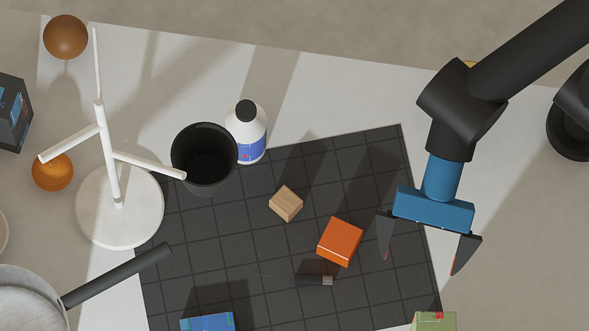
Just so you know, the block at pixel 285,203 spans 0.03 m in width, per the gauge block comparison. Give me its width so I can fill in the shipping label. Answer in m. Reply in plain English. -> The physical width of the block at pixel 285,203 comes out to 0.03 m.
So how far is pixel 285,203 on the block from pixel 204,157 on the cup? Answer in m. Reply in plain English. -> The Euclidean distance from pixel 285,203 on the block to pixel 204,157 on the cup measures 0.16 m.
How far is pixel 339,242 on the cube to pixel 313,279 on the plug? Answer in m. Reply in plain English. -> In the real scene, pixel 339,242 on the cube and pixel 313,279 on the plug are separated by 0.05 m, point to point.
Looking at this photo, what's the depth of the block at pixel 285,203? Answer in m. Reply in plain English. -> The distance from the camera to the block at pixel 285,203 is 2.4 m.
